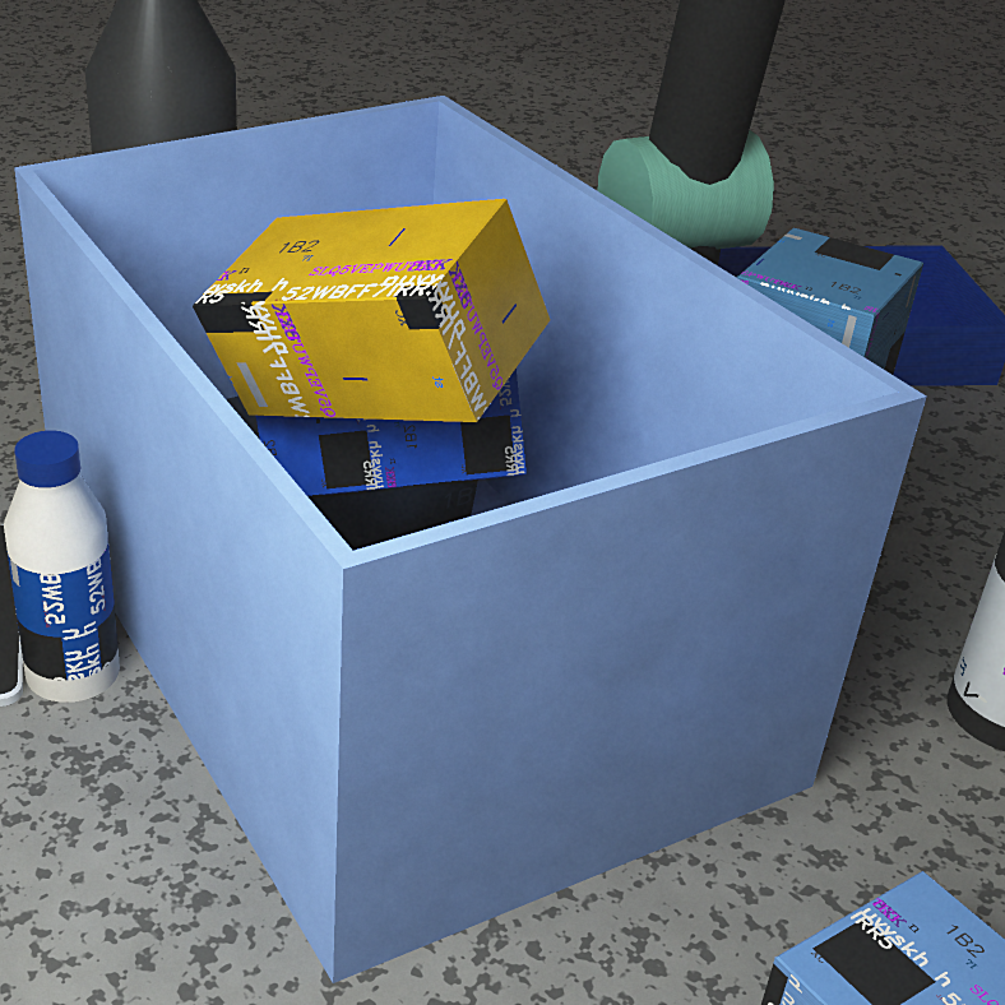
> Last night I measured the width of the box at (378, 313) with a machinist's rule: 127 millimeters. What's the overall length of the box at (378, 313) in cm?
20.2 centimetres.
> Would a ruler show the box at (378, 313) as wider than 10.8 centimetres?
Yes.
